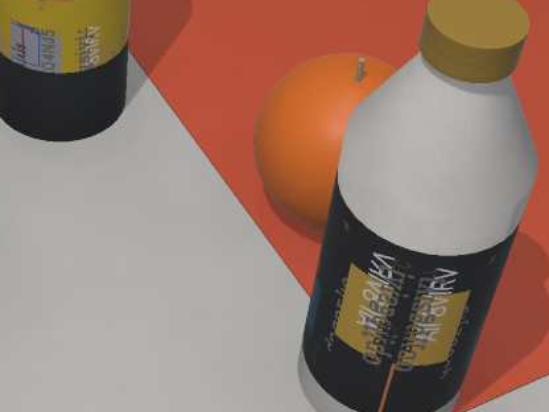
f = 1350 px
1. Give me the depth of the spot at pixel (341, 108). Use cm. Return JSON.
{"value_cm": 52.3}
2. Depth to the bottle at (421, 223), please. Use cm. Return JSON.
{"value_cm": 41.6}
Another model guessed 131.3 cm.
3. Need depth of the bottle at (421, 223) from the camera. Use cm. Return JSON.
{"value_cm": 41.6}
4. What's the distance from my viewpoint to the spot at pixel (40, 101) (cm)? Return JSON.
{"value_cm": 57.2}
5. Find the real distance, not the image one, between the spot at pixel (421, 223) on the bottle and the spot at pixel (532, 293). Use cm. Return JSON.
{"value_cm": 15.8}
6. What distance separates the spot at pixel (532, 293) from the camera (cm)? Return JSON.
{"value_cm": 55.8}
